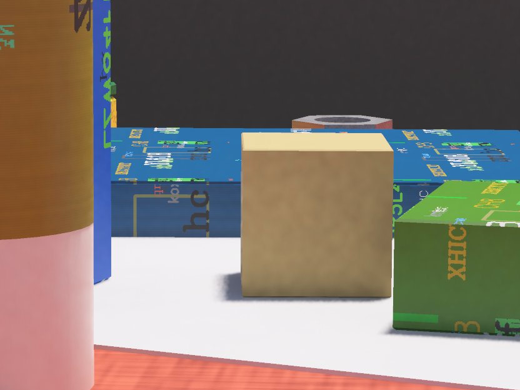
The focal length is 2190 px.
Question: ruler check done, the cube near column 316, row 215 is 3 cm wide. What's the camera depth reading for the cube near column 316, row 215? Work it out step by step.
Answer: True span ≈ 3.0 cm (from the question)
Endpoints: (240, 214), (392, 214)
Span in pixels = 392 − 240 = 152 px
Depth = focal length × true span / span in pixels = 2190 × 3.0 / 152 = 43.2 cm
